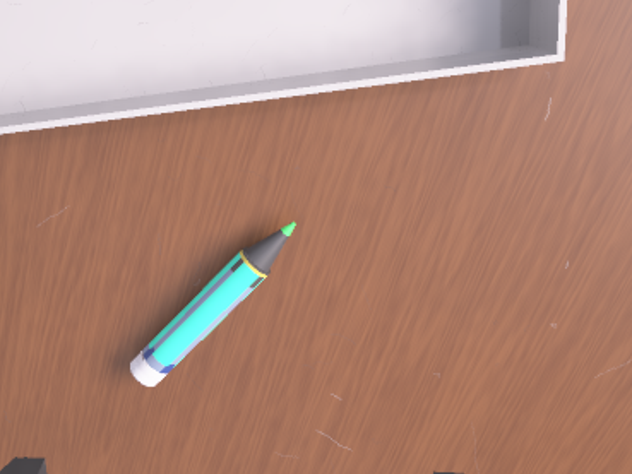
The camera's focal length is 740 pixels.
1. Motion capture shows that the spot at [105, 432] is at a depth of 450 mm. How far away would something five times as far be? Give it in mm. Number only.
2250
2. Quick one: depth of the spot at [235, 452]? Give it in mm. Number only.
461
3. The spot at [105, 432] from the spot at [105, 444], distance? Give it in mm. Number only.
9
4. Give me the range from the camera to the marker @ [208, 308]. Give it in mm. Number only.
403
